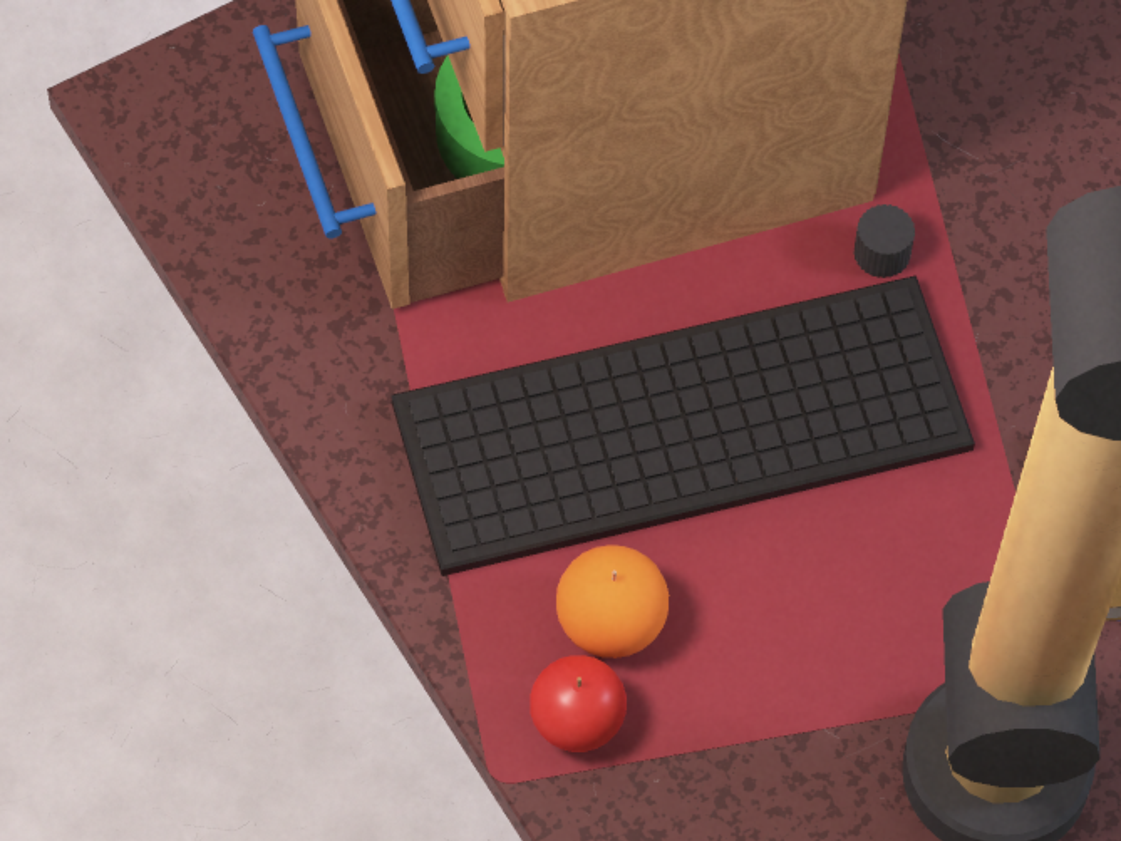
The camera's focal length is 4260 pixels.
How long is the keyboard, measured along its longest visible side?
roughly 0.36 meters

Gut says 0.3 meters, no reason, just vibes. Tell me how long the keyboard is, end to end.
roughly 0.36 meters

